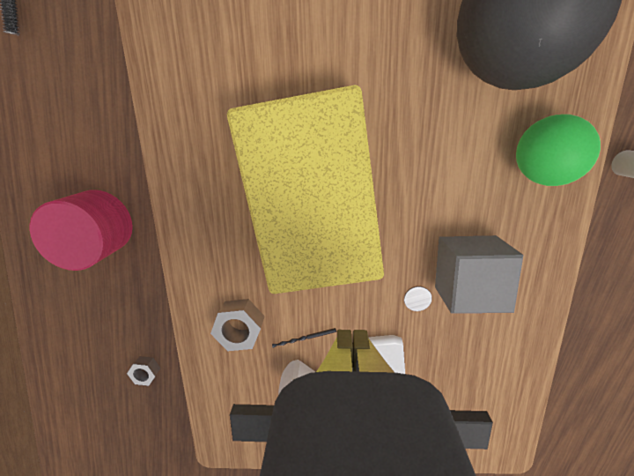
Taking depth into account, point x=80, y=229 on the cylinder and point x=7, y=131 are 90 mm apart.
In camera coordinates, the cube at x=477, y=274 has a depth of 207 mm.
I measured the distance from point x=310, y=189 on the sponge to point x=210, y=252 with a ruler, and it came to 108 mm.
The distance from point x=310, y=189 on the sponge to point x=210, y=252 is 108 mm.
